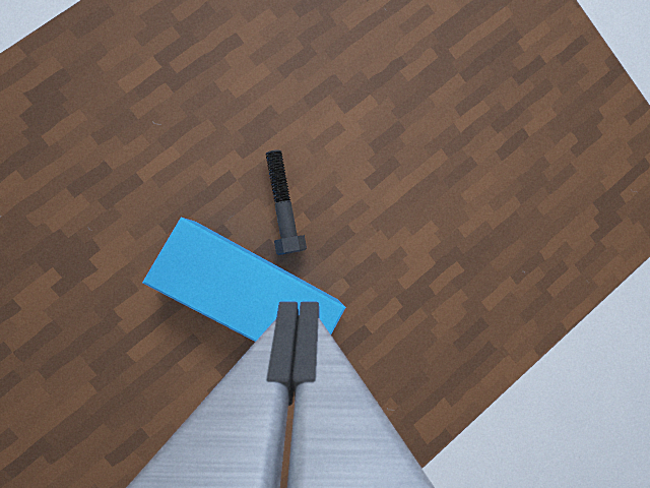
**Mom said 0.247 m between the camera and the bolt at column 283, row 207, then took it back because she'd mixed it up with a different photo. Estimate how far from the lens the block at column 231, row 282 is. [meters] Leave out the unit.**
0.208

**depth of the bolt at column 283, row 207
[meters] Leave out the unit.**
0.234

